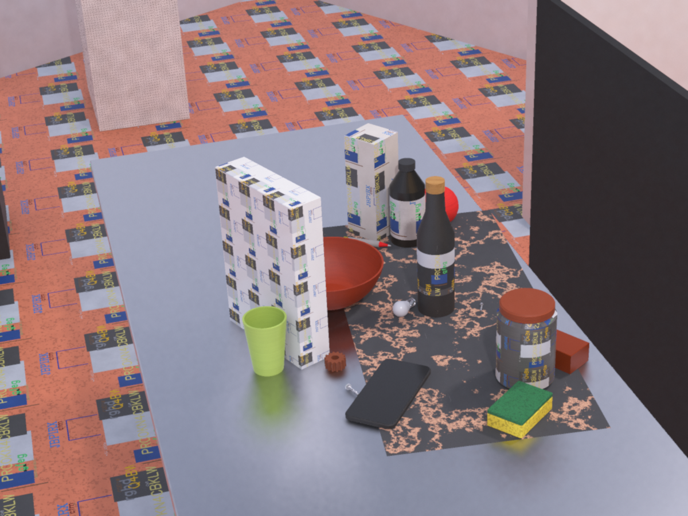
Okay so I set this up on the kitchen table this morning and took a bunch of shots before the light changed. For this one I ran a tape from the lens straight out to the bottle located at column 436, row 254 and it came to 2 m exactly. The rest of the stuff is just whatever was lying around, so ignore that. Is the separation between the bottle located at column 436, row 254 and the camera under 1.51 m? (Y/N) N
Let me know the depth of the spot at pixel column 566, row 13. 2.62 m
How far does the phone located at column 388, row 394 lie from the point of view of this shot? 1.86 m
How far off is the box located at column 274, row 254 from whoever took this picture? 1.89 m
